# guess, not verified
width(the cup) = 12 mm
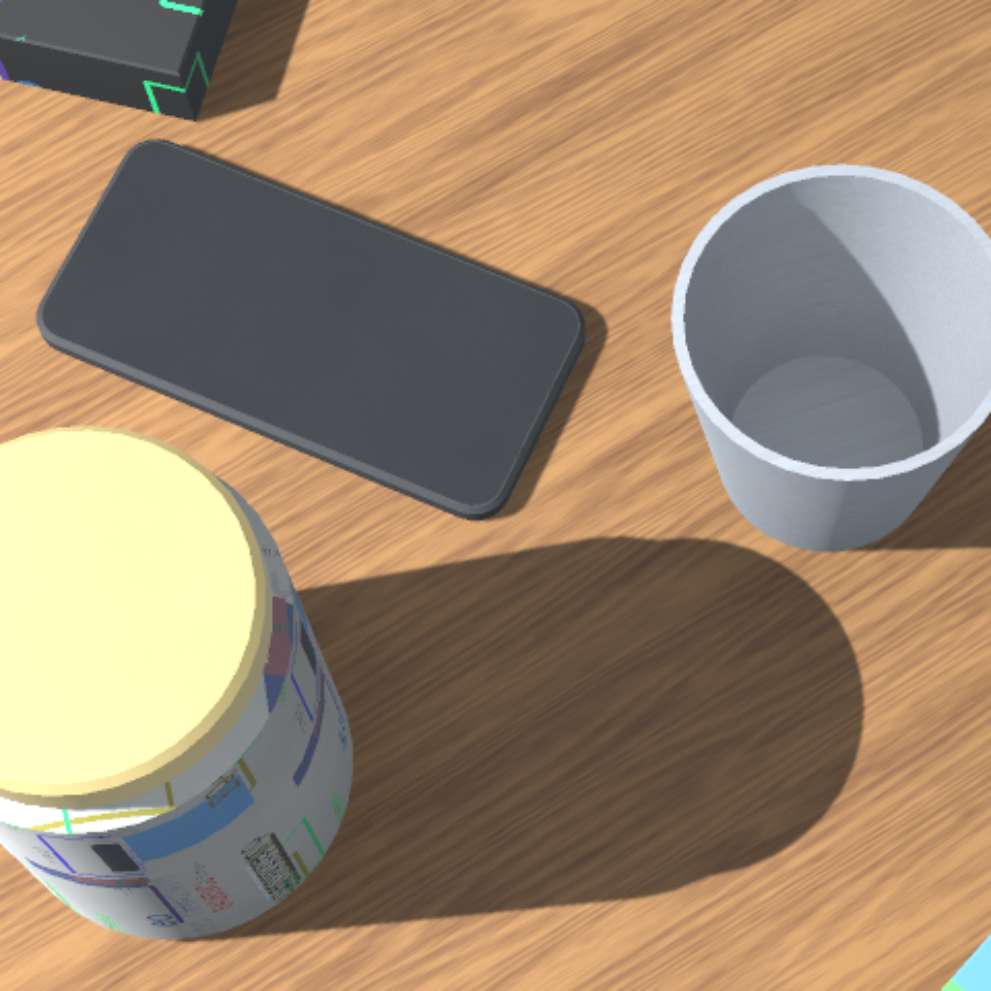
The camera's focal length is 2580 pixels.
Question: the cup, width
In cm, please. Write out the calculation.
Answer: Depth ≈ 62.8 cm
Edges: (696, 240), (961, 448)
Apparent size = √((961 − 696)² + (448 − 240)²) = 337 px
Real size = depth × apparent size / focal length = 62.8 × 337 / 2580 = 8.2 cm
